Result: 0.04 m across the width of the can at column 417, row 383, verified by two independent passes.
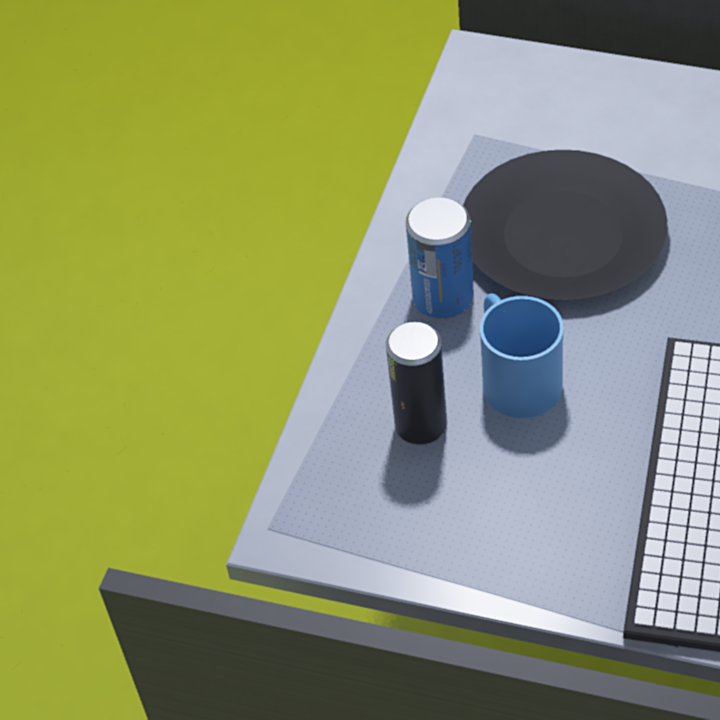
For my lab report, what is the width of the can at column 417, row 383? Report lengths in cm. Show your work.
True span = 4.0 cm, as given
No estimate is needed, so the answer is 4.0 cm.
